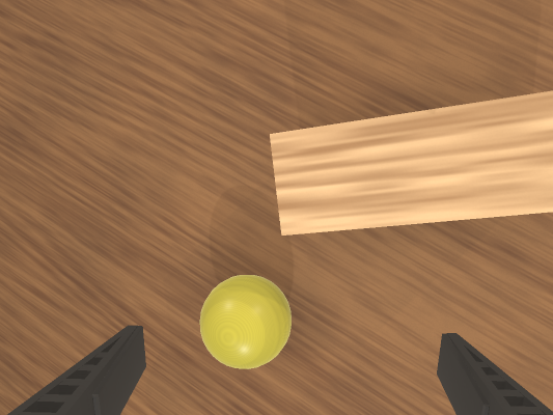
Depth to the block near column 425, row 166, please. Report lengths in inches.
The block near column 425, row 166 is at a depth of 7.2 inches.

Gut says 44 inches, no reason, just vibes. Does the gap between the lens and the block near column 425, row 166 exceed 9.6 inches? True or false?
false

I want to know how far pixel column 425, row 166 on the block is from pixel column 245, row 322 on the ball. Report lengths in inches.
In the real scene, pixel column 425, row 166 on the block and pixel column 245, row 322 on the ball are separated by 5 inches, point to point.

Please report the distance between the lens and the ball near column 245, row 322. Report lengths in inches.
The ball near column 245, row 322 has a depth from the camera of 9.2 inches.

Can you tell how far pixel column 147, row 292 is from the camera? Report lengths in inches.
Measured from the camera, pixel column 147, row 292 is 12.4 inches away.

